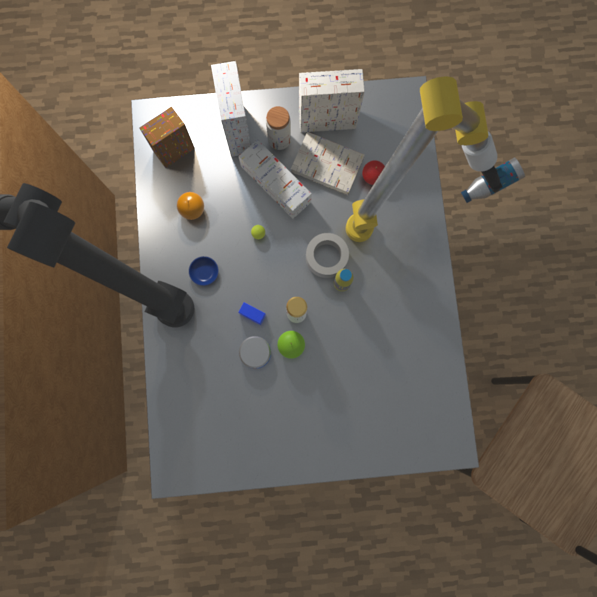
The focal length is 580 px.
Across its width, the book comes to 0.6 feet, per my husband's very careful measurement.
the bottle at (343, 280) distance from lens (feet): 5.1
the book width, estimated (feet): 0.6
